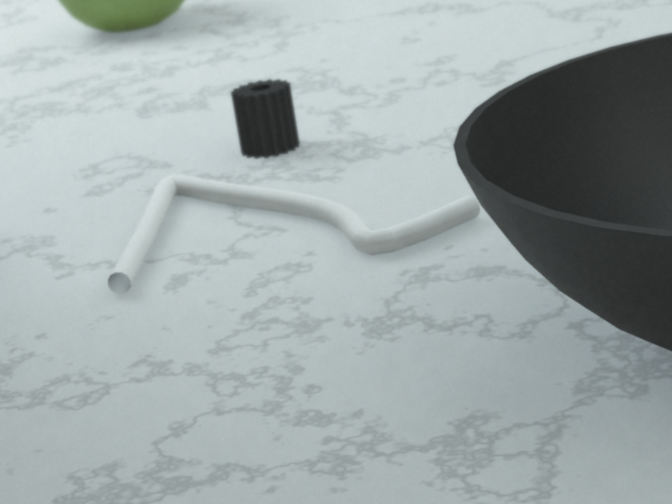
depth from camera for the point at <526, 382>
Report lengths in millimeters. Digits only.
403
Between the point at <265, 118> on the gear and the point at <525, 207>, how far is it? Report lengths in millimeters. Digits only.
246
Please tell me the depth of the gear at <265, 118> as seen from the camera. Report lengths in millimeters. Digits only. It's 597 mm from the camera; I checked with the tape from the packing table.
597
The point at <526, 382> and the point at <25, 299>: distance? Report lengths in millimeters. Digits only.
171
